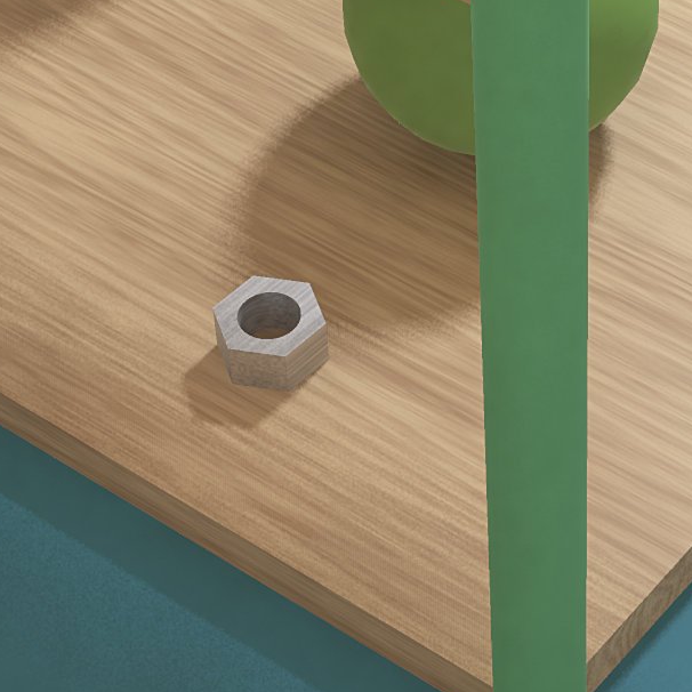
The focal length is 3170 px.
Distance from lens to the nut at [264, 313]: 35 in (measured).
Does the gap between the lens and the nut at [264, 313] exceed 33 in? yes
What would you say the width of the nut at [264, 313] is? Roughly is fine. approx. 1 in
